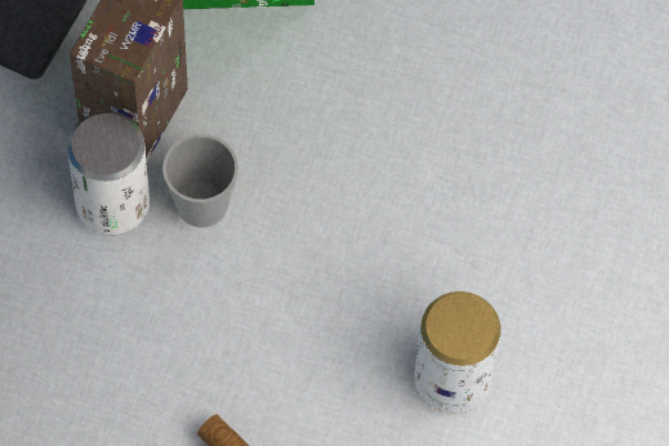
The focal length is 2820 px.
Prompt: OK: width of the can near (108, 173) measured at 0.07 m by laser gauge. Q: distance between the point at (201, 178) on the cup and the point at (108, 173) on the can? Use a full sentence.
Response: Going straight from the point at (201, 178) on the cup to the point at (108, 173) on the can covers 0.15 m.

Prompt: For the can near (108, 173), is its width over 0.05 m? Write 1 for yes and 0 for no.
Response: 1

